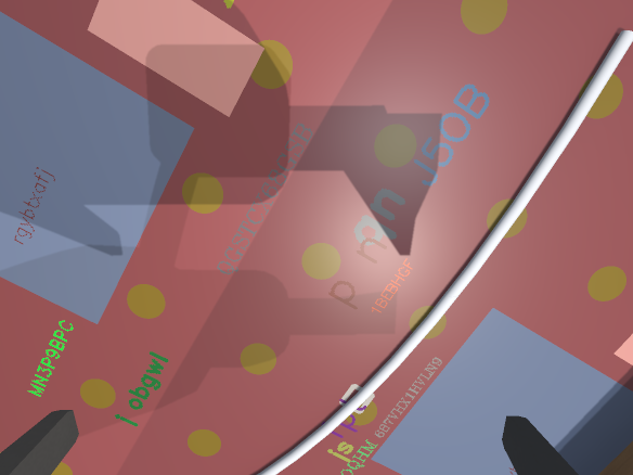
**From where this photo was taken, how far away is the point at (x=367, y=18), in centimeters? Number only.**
13.6

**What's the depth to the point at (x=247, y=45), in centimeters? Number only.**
14

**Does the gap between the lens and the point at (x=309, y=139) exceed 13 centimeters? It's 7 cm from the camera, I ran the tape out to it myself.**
No

